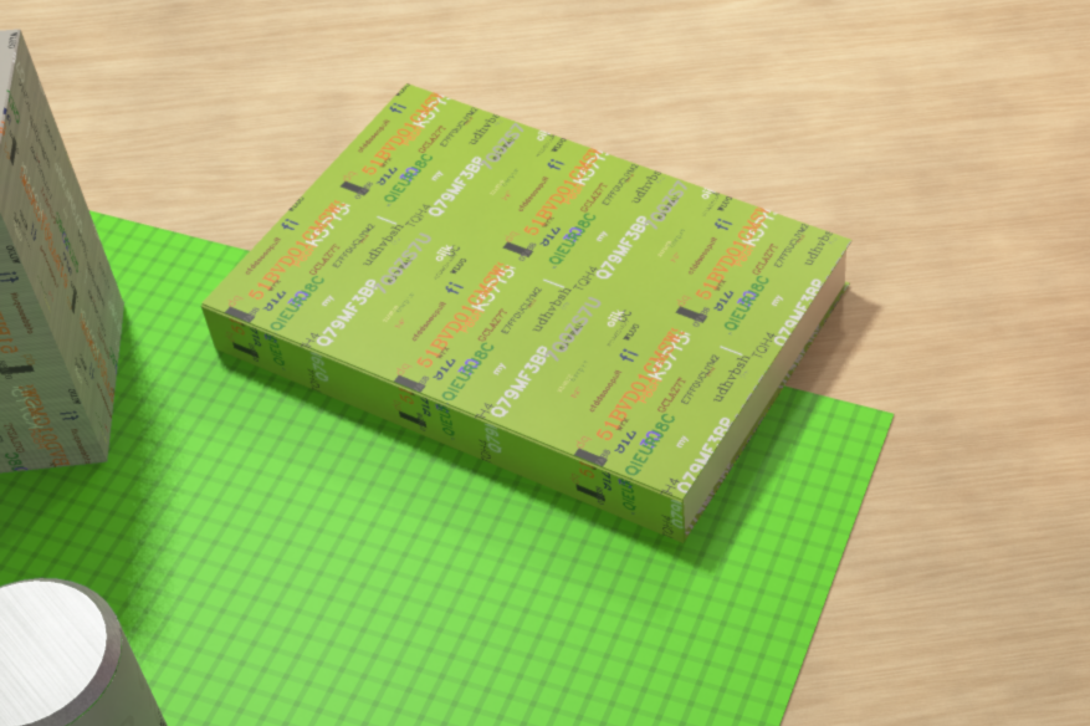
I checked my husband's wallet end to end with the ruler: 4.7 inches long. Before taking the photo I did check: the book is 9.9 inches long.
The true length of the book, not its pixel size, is 9.9 inches.
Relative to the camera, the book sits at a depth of 34.2 inches.
